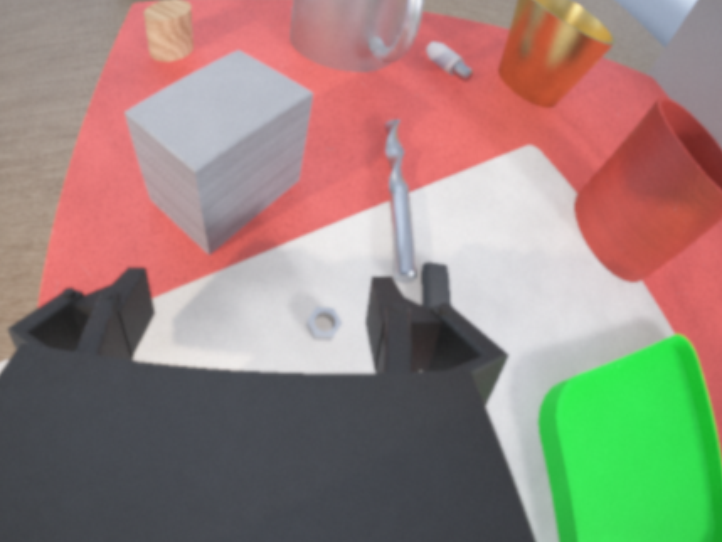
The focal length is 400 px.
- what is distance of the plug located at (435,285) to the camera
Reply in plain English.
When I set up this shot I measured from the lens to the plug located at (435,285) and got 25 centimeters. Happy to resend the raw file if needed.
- The depth at the plug located at (435,285) is 25 centimeters.
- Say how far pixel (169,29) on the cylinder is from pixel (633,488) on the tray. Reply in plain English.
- The segment joining pixel (169,29) on the cylinder and pixel (633,488) on the tray has a length of 53.2 centimeters.
